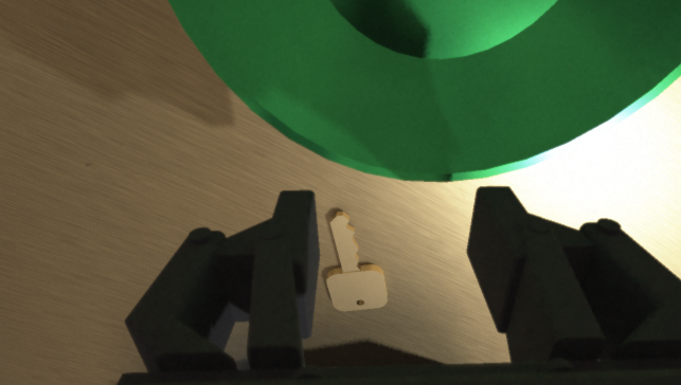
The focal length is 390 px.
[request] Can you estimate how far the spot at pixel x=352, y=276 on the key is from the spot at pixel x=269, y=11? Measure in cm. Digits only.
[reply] 11.3
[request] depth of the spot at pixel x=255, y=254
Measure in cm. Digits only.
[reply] 7.8
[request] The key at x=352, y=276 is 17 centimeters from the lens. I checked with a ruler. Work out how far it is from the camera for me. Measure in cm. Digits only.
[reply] 17
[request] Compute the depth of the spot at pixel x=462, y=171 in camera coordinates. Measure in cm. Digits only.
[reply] 11.4
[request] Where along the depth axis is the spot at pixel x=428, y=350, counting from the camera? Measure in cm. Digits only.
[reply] 20.6
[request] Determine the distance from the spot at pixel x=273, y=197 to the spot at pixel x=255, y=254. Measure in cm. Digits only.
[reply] 7.7
